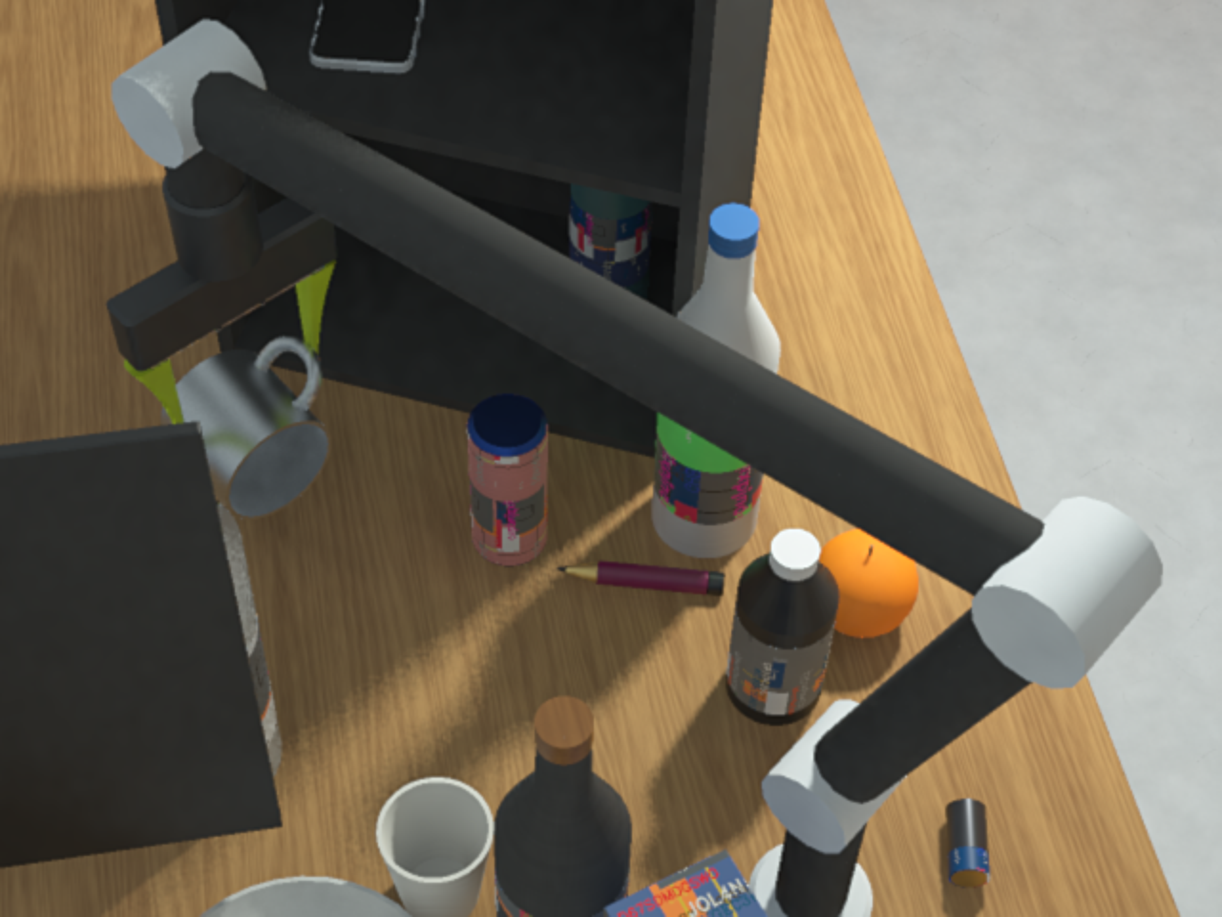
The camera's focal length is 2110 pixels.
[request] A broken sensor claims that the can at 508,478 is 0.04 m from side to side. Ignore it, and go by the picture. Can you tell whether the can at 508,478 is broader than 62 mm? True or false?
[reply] false
